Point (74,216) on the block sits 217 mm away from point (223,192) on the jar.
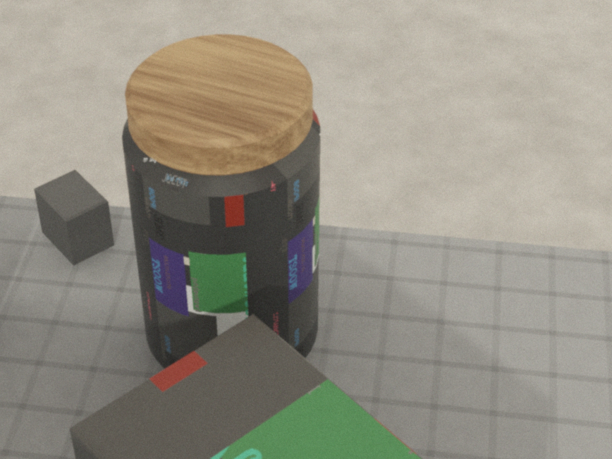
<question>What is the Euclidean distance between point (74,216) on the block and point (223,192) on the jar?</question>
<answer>217 mm</answer>
